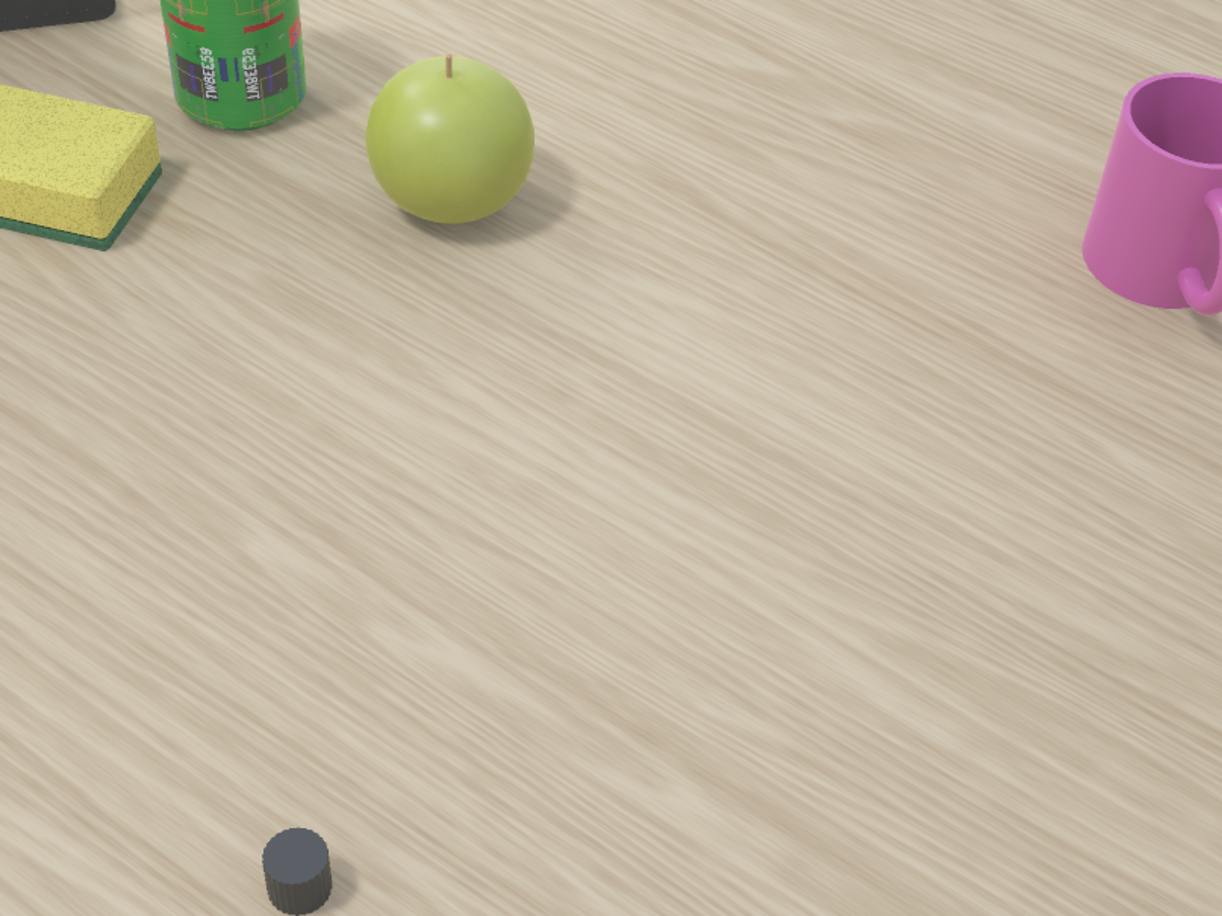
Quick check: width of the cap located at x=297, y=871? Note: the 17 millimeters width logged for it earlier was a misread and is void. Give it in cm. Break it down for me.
Distance ≈ 60.5 cm
Endpoints: (265, 876), (328, 867)
Span in the image = √((328 - 265)² + (876 - 867)²) = 64 px
Focal length ≈ 1930 px
True span = distance · span in the image / focal length = 60.5 · 64 / 1930 = 2.0 cm
